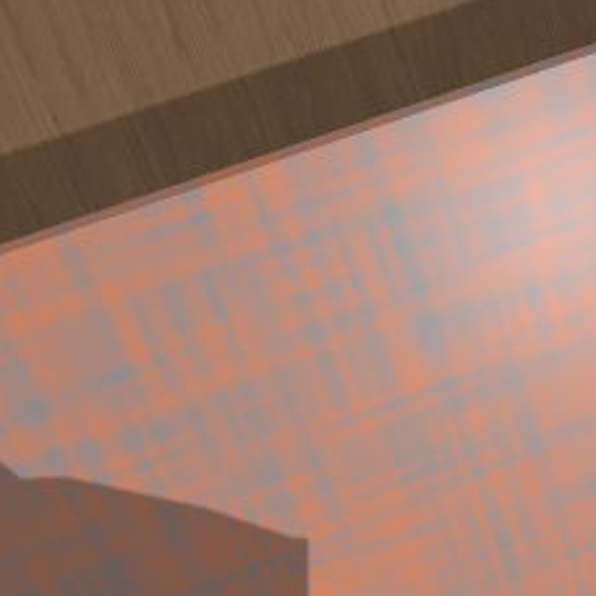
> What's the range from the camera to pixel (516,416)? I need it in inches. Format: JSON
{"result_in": 7.9}
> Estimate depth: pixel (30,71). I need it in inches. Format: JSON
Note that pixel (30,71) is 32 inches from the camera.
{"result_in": 32}
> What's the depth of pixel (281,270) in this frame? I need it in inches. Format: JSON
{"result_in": 7.1}
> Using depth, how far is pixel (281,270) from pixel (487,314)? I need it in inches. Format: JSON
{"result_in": 1.7}
